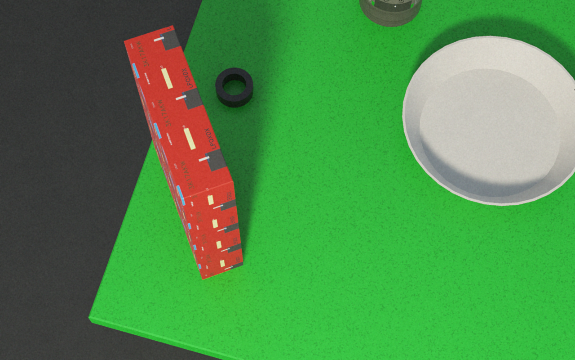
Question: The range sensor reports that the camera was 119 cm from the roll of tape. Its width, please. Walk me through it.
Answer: Distance = 119.0 cm, as given
Edge pixels: (215, 87), (253, 87)
Apparent size = 253 - 215 = 38 px
Focal length ≈ 1040 px
True size = distance * apparent size / focal length = 119.0 * 38 / 1040 = 4.3 cm
